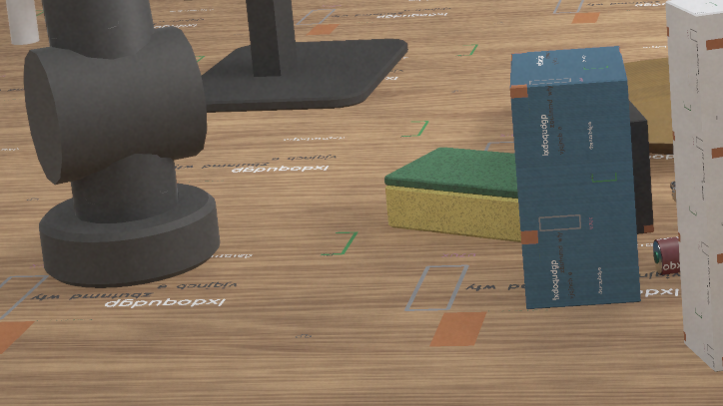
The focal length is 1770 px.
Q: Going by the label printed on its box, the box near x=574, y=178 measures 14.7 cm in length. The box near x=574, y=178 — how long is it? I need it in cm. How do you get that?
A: Real size = 14.7 cm (as stated)
So the length is 14.7 cm.
